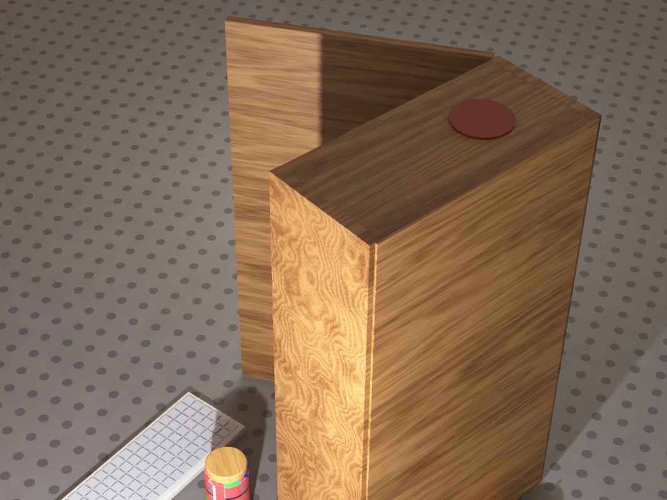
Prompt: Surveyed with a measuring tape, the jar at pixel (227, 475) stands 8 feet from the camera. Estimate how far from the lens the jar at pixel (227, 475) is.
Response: 8 feet, going by the figure you gave.

